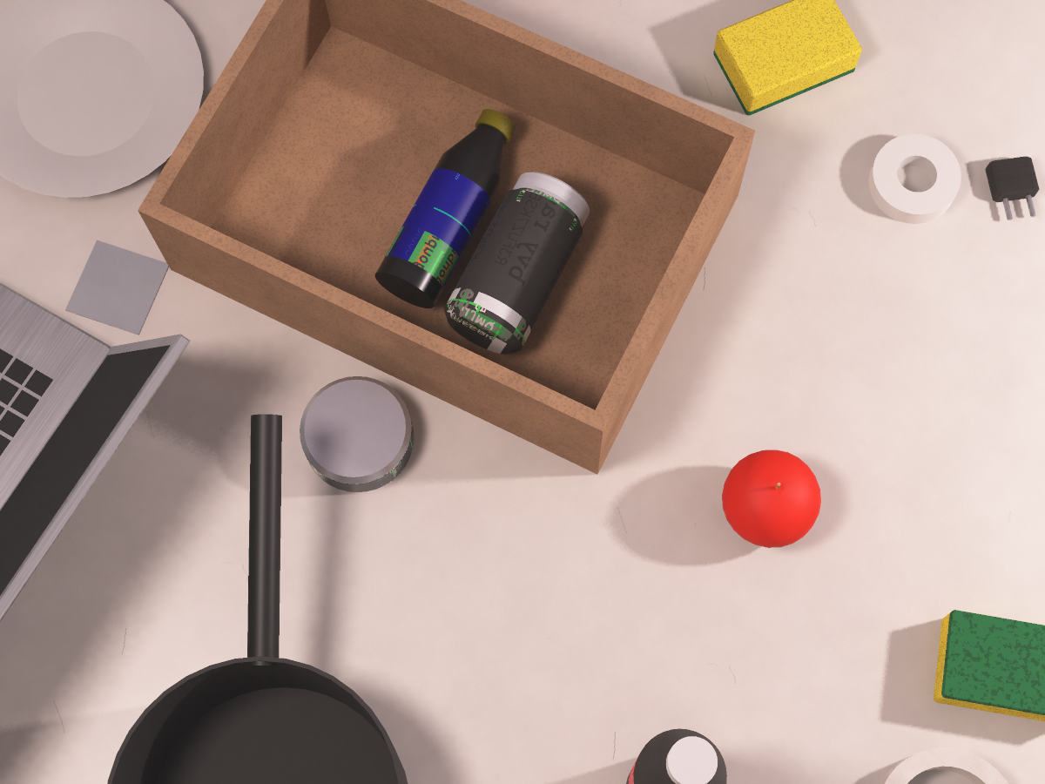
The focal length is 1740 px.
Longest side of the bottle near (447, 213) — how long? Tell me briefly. Looks like 17 cm.
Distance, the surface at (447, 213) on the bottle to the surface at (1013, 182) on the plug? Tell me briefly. Roughly 45 cm.
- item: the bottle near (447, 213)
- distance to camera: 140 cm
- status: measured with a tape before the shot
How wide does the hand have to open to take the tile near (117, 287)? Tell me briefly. 7 cm
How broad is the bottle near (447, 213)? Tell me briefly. 5 cm
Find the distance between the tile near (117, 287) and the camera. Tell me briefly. 144 cm.
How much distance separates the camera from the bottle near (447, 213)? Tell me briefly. No need to estimate: it's 140 cm.
